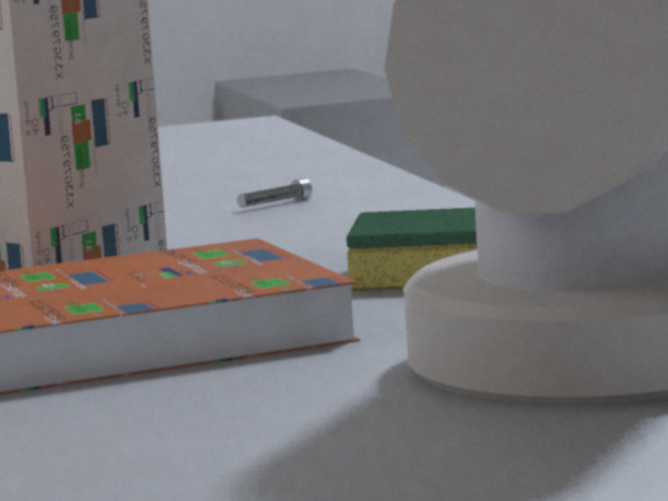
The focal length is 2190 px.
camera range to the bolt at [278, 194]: 1.229 meters
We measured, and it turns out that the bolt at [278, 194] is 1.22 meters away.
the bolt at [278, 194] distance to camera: 1.22 meters
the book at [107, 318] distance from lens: 0.841 meters
